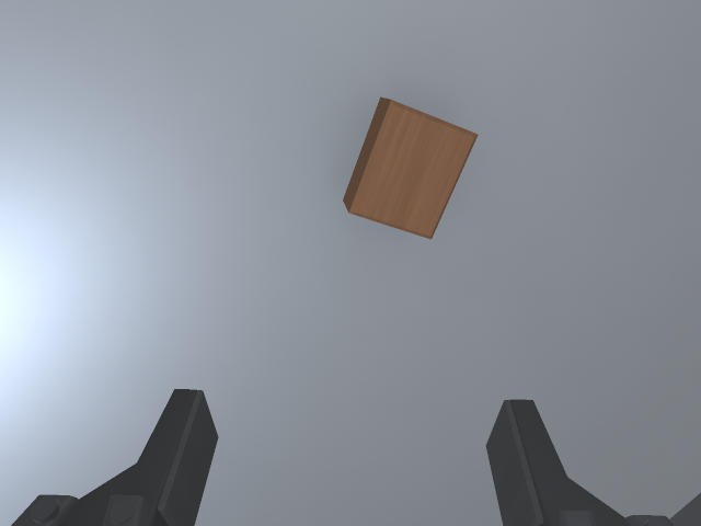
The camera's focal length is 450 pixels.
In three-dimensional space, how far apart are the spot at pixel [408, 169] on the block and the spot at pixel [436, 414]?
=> 12 centimeters
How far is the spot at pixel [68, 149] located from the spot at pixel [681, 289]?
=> 24.5 centimeters
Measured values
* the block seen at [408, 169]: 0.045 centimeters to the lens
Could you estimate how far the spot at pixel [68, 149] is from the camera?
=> 14.1 centimeters
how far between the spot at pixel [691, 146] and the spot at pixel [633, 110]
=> 3.1 centimeters
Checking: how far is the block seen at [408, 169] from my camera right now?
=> 0.045 centimeters can't be right. It looks like about 14 centimeters.
